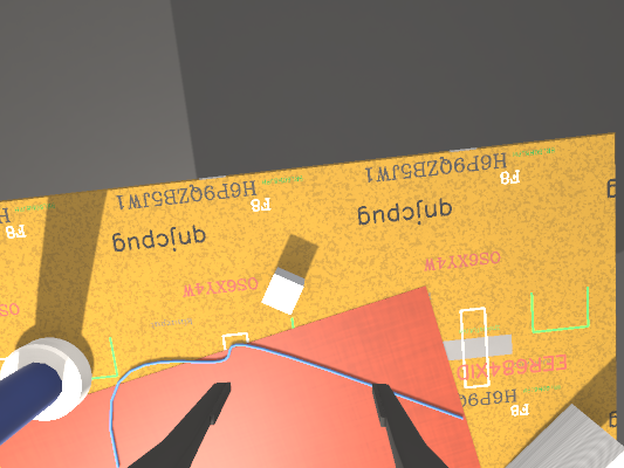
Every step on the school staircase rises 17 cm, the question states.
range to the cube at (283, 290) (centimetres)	36
